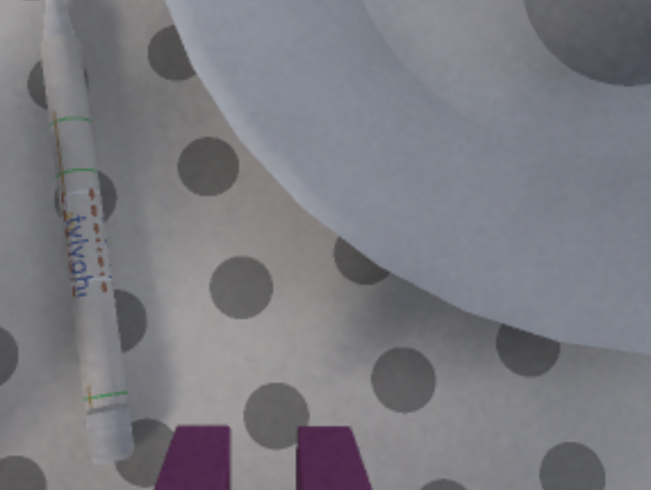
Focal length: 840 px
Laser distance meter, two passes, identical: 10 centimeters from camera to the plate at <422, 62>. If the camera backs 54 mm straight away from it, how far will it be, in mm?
154

